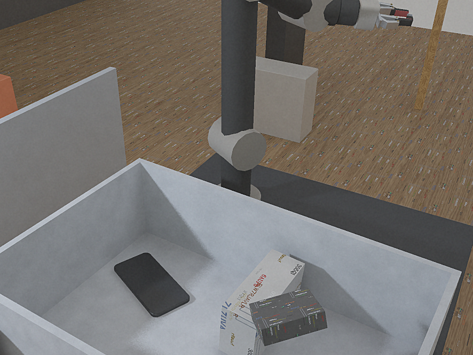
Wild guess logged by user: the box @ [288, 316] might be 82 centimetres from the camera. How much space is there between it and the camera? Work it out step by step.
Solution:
Actual size ~ 9.4 cm
Edges: (255, 325), (321, 306)
Size in the image = sqrt((321 - 255)**2 + (325 - 306)**2) = 69 px
Focal length ~ 530 px
Depth = focal length * actual size / size in the image = 530 * 9.4 / 69 = 72.2 cm
